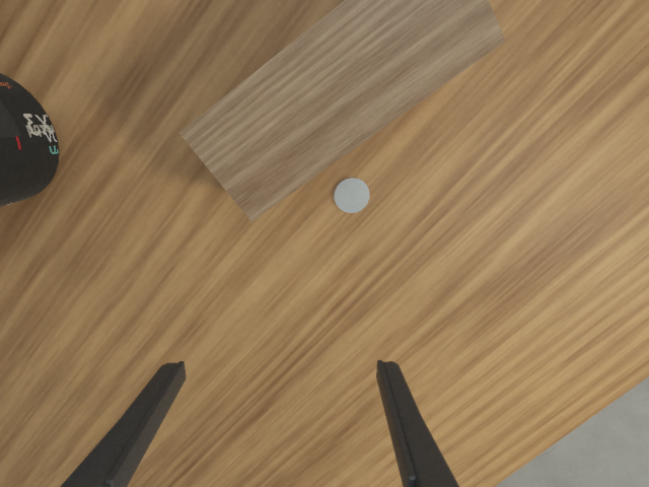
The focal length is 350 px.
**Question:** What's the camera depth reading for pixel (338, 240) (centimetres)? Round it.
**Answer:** 23 centimetres, roughly.

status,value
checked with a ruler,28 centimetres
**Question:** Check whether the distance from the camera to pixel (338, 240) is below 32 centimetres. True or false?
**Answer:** True

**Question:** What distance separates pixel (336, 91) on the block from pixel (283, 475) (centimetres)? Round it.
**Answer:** Straight line: 38 centimetres.

